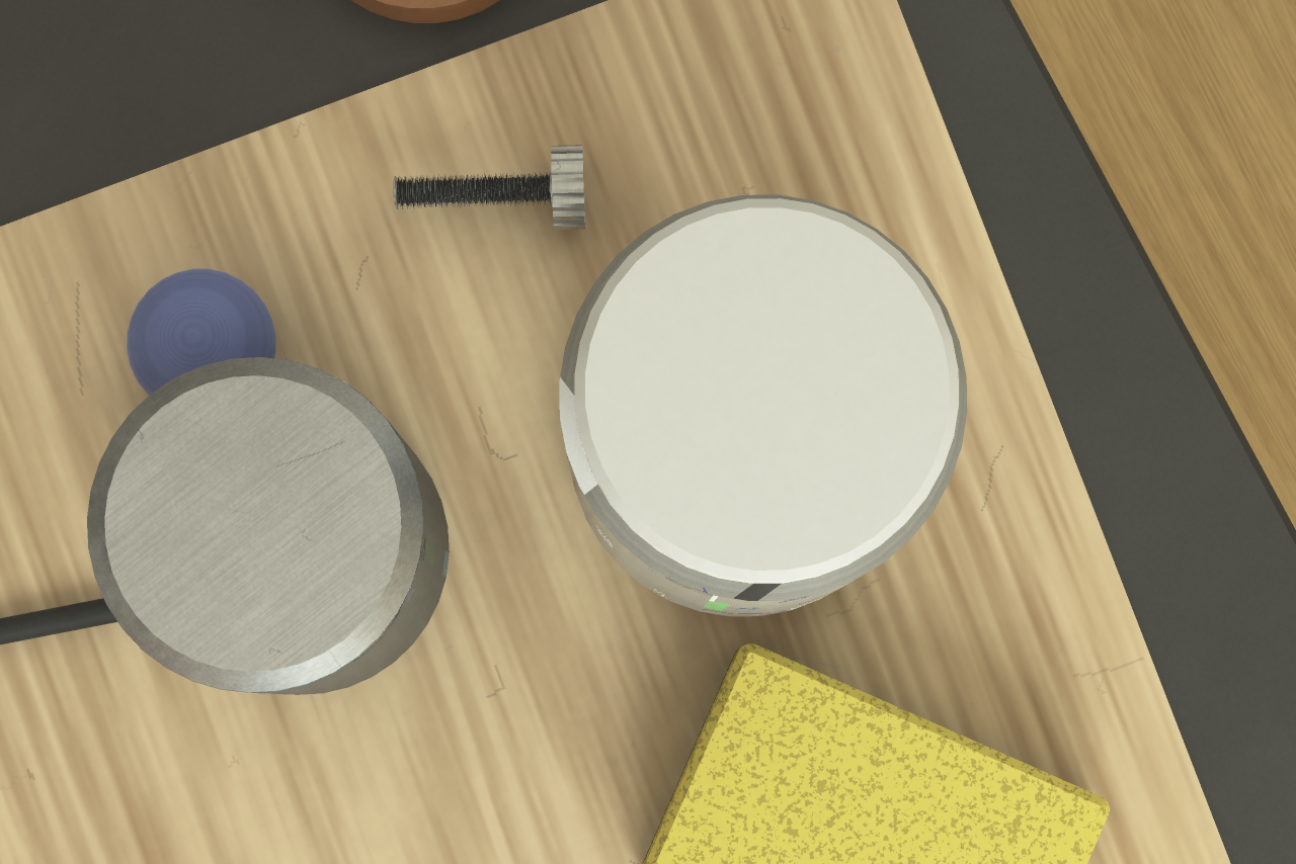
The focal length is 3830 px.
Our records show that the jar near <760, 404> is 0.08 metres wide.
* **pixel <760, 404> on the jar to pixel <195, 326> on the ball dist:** 0.17 metres
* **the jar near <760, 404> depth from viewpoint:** 0.72 metres
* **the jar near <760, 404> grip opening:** 0.08 metres
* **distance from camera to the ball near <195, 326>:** 0.84 metres
